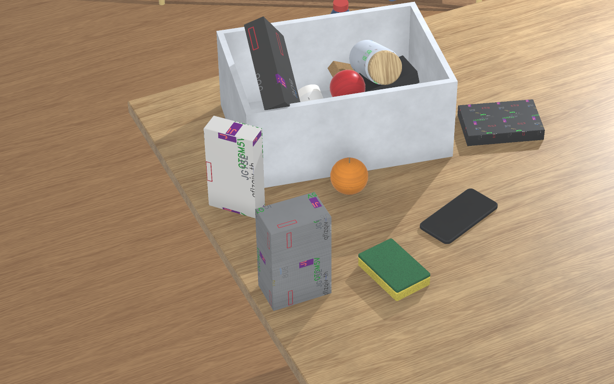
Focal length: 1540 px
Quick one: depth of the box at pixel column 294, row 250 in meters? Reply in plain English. About 2.4 metres from the camera.
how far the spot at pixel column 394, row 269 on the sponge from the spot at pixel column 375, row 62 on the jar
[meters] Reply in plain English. Looks like 0.4 metres.
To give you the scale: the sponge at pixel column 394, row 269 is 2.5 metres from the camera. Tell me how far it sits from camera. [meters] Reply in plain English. Using the given value, 2.5 metres.
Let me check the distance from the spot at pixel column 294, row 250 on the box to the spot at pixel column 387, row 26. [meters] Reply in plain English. I get 0.6 metres.
